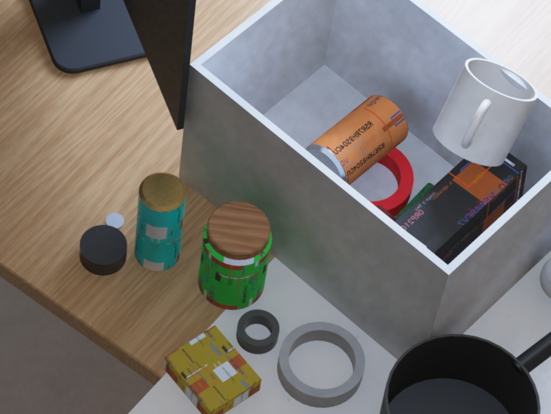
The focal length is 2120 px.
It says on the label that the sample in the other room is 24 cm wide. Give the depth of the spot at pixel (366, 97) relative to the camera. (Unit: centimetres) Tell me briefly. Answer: About 262 cm.
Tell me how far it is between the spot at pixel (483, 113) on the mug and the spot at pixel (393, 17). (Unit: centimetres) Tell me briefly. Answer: About 24 cm, straight-line.
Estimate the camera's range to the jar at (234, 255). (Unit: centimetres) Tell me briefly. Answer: Roughly 234 cm.
